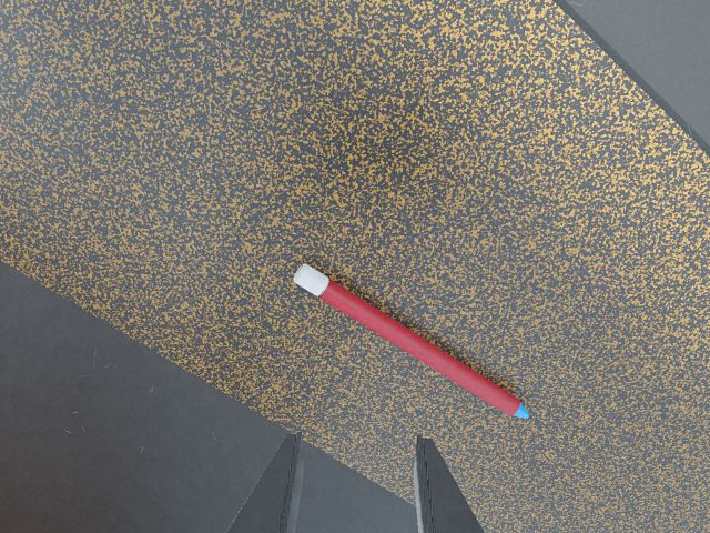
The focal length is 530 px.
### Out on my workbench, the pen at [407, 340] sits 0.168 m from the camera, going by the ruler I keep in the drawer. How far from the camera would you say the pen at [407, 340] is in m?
0.168 m

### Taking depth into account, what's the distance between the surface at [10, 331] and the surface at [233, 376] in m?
0.078 m

